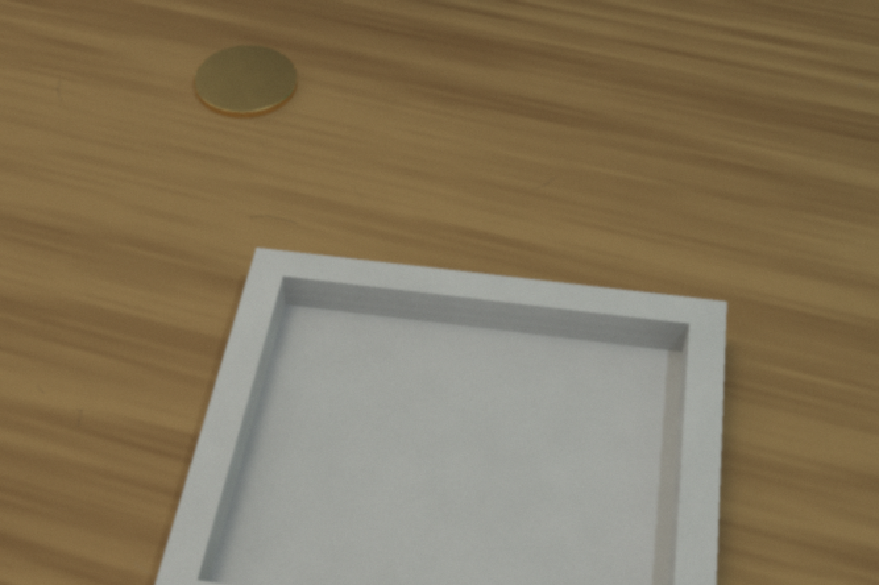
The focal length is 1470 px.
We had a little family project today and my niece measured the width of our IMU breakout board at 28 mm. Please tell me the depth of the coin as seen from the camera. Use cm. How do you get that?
True size ≈ 2.4 cm
Endpoints: (194, 81), (297, 81)
Apparent size = 297 - 194 = 103 px
Depth = focal length * true size / apparent size = 1470 * 2.4 / 103 = 34.3 cm
